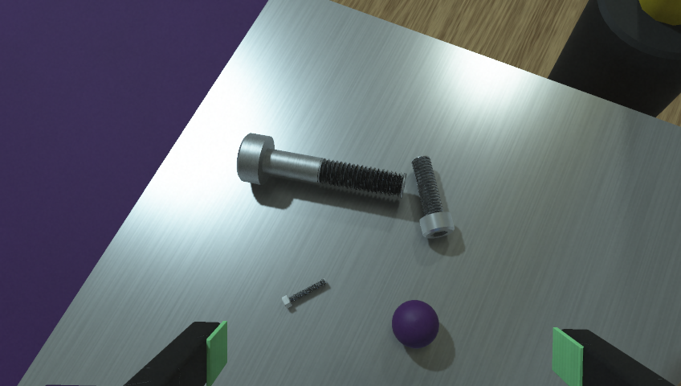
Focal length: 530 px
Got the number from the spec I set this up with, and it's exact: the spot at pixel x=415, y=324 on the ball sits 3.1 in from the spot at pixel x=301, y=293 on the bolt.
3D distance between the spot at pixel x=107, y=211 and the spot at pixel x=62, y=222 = 1.3 in
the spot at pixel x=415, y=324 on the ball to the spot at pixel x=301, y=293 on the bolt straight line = 3.1 in
